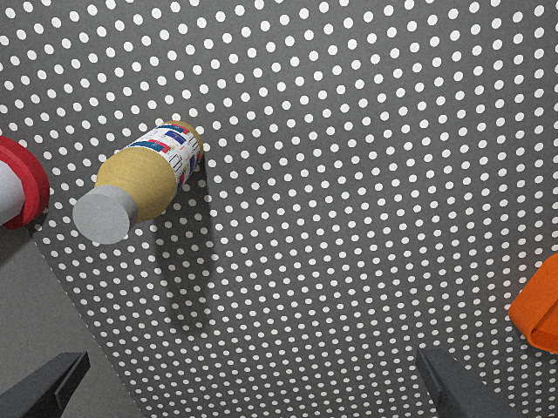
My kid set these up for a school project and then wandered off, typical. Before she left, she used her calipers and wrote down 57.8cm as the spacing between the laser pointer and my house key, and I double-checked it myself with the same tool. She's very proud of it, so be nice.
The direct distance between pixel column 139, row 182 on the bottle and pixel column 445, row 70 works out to 25.8cm.
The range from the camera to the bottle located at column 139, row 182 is 21.6cm.
